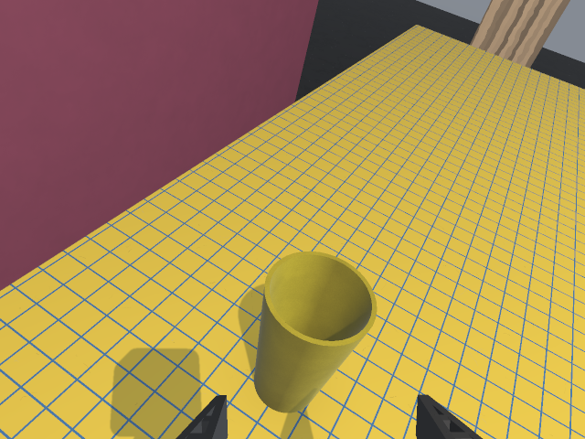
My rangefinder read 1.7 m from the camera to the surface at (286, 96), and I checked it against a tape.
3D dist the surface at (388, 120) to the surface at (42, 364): 0.701 m
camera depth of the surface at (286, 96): 1.7 m
